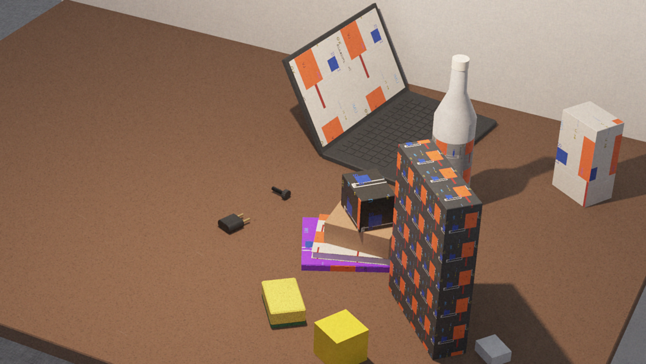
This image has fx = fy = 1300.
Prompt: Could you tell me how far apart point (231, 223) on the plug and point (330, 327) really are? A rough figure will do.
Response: 0.4m

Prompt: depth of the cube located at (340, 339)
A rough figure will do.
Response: 2m

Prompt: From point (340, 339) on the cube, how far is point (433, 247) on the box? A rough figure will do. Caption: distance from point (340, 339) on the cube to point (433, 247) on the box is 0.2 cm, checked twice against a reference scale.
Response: I think there's been a mix-up: it looks like 0.2m, not 0.2 cm.

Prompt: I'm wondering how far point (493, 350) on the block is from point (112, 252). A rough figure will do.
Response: 0.7m

